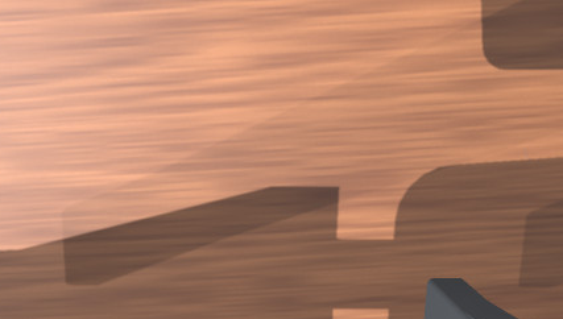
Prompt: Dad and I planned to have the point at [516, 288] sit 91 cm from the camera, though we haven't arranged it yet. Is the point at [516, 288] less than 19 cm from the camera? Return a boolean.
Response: True

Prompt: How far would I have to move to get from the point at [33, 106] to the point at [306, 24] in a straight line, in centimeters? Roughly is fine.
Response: 6

